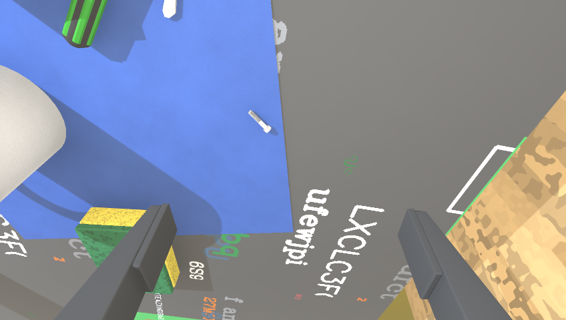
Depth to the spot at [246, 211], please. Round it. Measured from the camera, the spot at [246, 211] is 25 cm away.
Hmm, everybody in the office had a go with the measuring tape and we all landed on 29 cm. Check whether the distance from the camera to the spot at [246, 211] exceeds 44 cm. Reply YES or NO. NO
